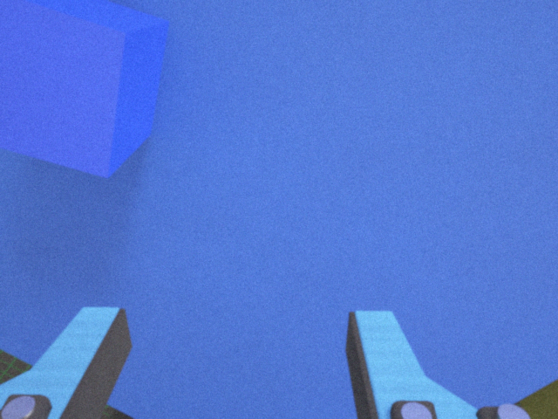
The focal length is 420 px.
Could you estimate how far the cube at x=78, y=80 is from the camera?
I'd estimate 12cm.
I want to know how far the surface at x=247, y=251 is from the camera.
Estimated at 20cm.
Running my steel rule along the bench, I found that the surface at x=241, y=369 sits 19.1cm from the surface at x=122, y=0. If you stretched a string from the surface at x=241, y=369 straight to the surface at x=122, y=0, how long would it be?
Using the given value, 19.1cm.
